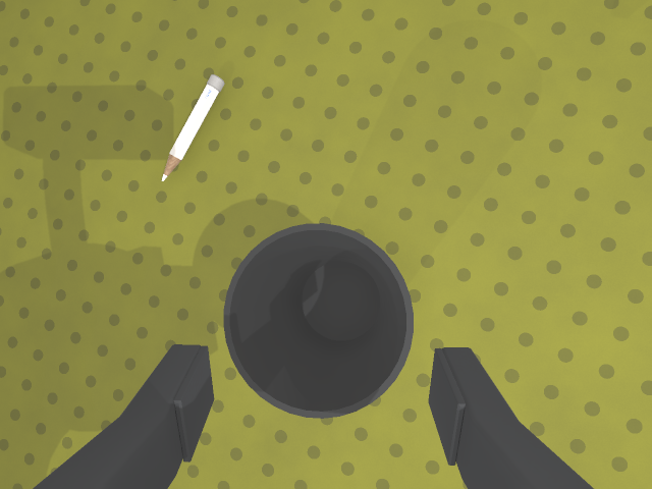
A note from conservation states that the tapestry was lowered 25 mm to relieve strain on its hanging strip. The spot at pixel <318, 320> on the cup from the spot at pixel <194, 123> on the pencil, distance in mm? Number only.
166
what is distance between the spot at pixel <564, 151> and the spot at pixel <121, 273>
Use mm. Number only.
321
